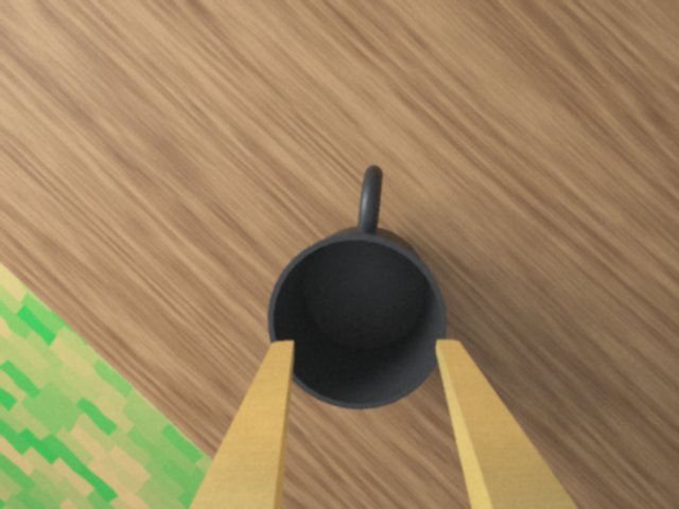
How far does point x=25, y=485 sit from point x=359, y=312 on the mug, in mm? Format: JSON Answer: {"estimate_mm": 1213}
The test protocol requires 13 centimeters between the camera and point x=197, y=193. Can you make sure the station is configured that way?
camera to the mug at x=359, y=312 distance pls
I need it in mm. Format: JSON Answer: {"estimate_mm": 307}
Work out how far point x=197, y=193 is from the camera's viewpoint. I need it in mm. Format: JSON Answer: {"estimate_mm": 314}
